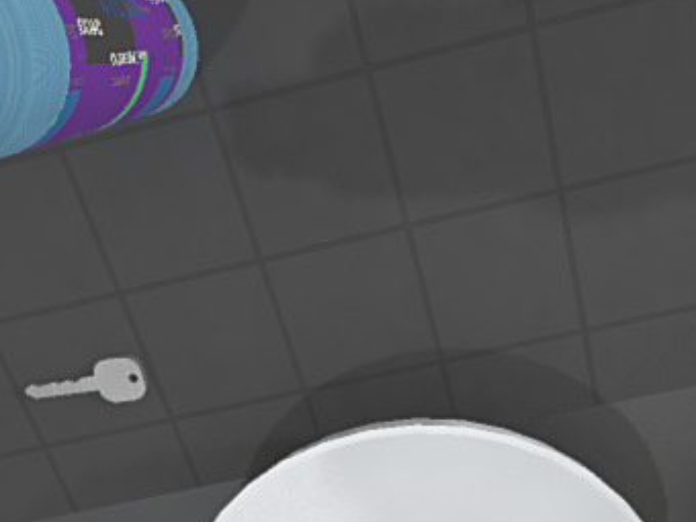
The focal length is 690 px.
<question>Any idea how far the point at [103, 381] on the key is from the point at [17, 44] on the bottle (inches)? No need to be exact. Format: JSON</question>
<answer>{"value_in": 7}</answer>
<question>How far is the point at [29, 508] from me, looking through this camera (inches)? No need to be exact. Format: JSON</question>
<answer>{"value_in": 12}</answer>
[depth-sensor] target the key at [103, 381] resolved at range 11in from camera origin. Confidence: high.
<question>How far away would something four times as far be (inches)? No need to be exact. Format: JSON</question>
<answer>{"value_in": 44}</answer>
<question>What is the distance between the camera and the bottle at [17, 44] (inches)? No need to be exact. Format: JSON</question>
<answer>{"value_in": 5}</answer>
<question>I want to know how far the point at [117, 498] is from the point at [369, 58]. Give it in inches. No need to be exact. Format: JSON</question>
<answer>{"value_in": 8}</answer>
